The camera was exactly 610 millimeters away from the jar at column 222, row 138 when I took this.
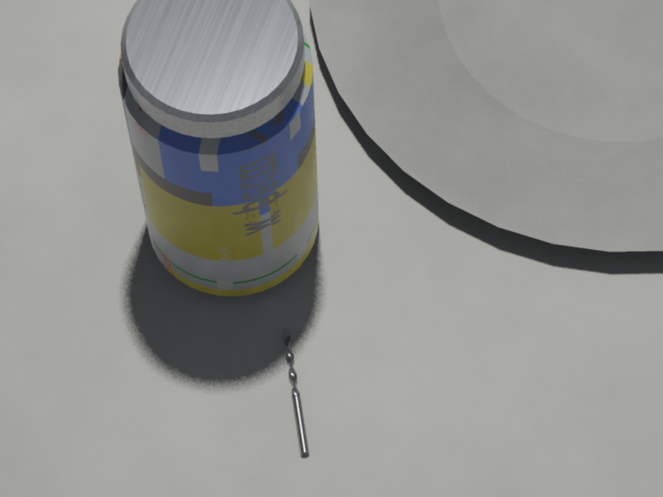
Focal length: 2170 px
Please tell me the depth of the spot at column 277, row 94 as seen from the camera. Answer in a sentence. It's 602 millimeters away.
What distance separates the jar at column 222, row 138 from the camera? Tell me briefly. 610 millimeters from the camera.
